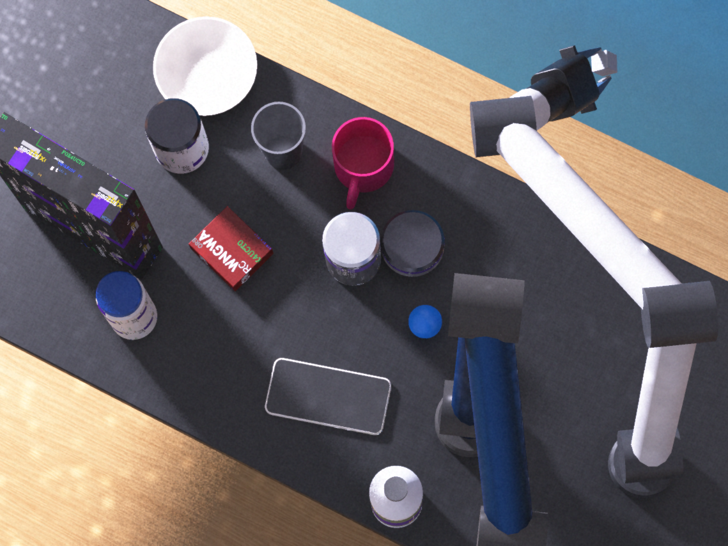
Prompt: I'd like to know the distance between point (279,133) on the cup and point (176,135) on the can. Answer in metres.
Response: I'd say 0.16m.

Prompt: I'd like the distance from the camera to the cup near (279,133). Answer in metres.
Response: It's 2.72m away.

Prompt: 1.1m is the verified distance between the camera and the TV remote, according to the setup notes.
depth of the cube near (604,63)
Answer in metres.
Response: It's 2.56m away.

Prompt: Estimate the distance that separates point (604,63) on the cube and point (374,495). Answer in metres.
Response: Straight line: 0.62m.

